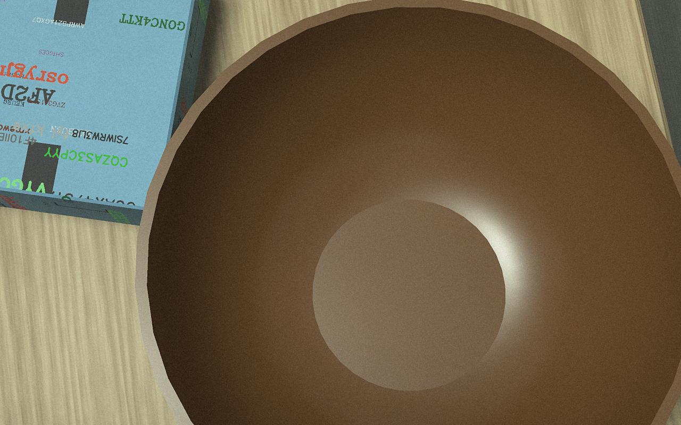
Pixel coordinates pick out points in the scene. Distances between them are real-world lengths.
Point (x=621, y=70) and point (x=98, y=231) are 17 cm apart.
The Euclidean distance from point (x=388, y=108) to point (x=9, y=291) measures 12 cm.
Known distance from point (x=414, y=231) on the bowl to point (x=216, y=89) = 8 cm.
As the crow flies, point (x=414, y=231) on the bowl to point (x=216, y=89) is 8 cm.
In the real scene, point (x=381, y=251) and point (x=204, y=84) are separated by 8 cm, point to point.
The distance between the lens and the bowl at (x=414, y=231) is 37 cm.
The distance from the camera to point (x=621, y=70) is 38 cm.
